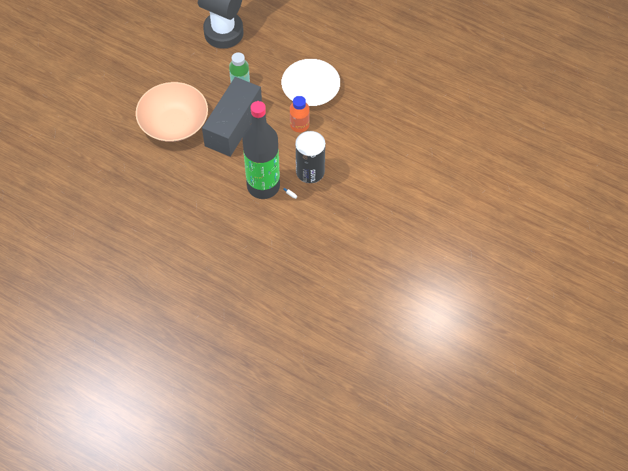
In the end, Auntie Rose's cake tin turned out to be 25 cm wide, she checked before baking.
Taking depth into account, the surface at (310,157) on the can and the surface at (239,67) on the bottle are 32 cm apart.
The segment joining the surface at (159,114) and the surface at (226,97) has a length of 18 cm.
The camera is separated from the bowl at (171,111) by 256 cm.
